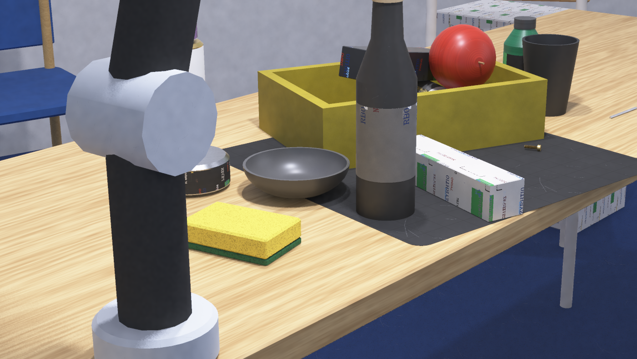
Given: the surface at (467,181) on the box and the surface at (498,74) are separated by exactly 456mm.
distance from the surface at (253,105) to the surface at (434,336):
1500mm.
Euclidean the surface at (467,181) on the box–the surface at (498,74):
456mm.
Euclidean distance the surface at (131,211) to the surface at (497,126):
890mm.
